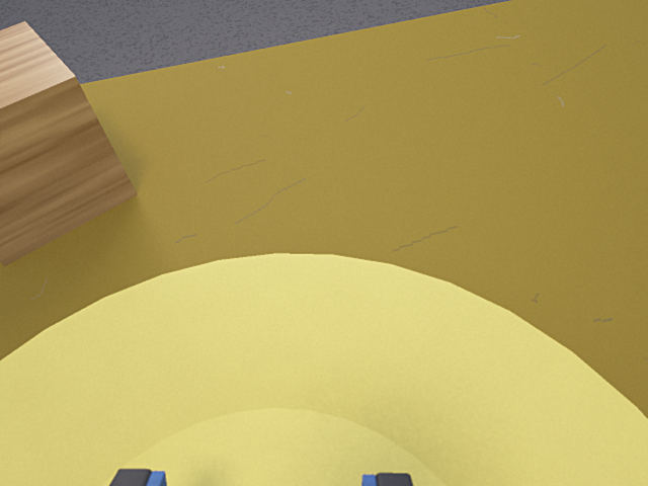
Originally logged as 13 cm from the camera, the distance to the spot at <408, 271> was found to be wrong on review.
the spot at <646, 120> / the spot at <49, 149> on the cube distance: 22 cm
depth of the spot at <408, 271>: 14 cm
